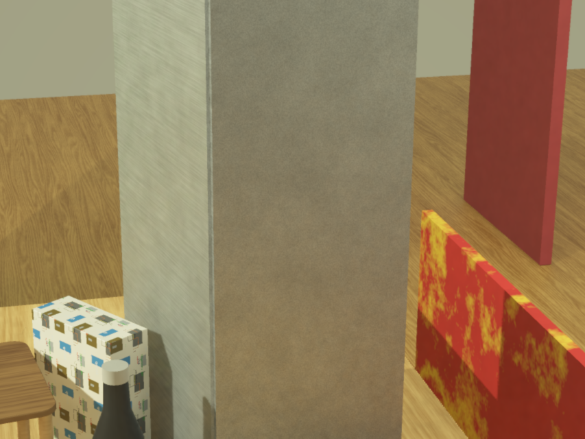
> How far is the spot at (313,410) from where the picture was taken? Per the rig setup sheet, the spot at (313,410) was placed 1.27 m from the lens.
1.27 m
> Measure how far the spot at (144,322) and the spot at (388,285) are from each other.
0.28 m
